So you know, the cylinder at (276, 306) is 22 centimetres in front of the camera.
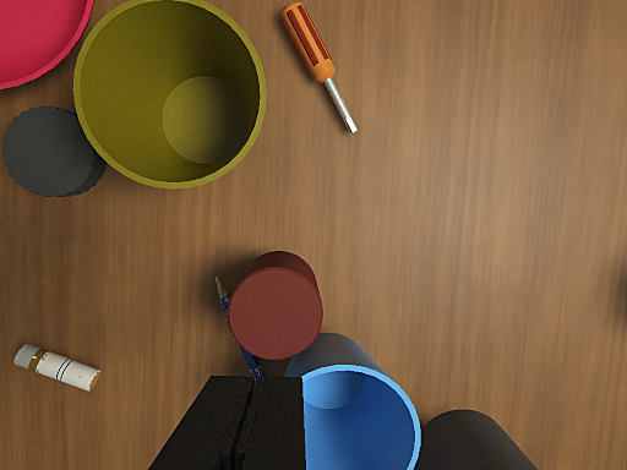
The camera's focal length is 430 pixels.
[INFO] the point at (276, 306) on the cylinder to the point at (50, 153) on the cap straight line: 16 centimetres
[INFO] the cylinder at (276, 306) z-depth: 22 centimetres
